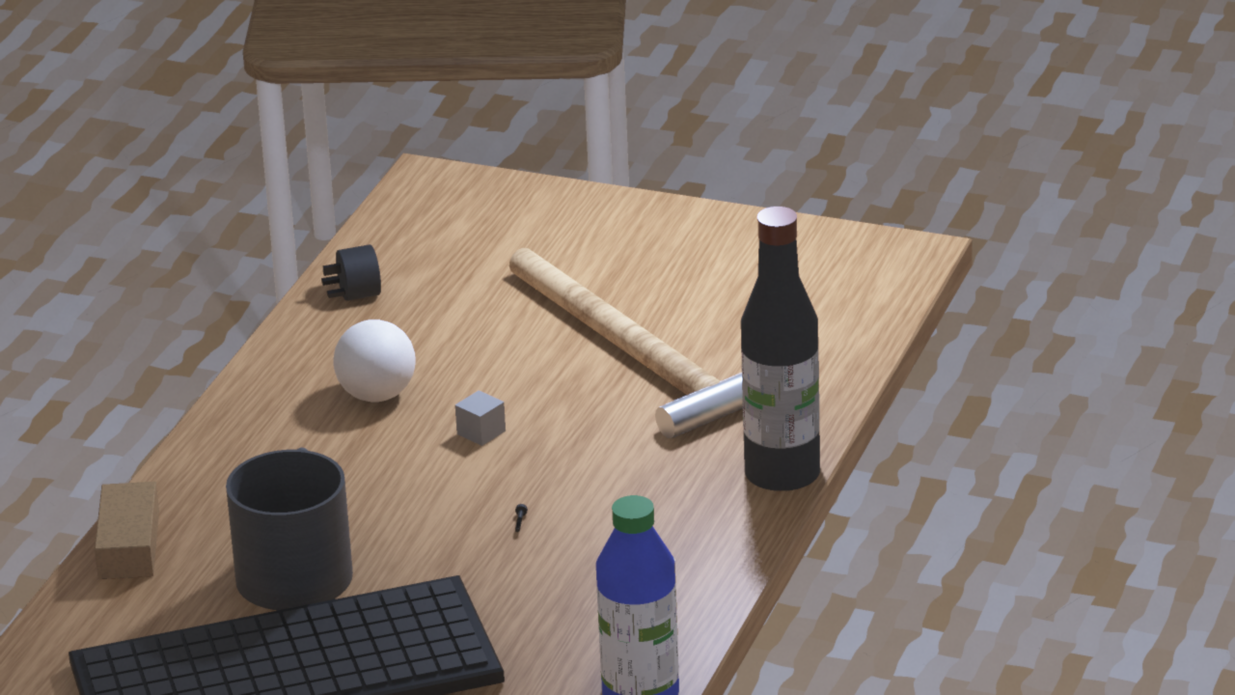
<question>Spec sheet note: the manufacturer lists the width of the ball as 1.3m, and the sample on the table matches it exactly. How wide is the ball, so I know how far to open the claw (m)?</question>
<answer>I think there's been a mix-up: it looks like 0.07m, not 1.3m.</answer>
